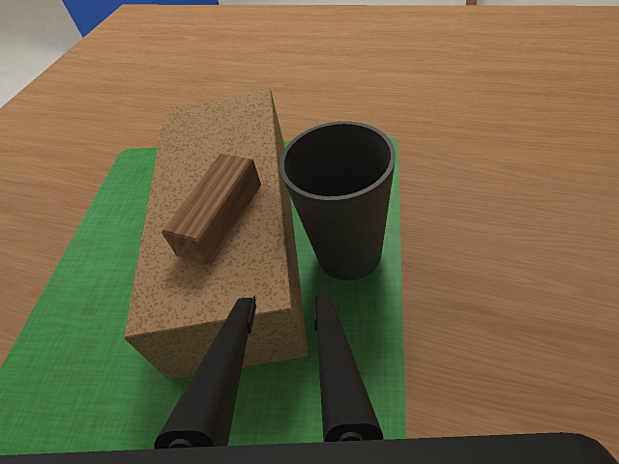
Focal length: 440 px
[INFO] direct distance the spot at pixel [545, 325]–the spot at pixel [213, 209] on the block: 0.24 metres
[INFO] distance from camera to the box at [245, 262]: 0.293 metres
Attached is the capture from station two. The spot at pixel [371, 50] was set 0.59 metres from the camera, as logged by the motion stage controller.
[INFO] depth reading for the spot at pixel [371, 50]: 0.59 metres
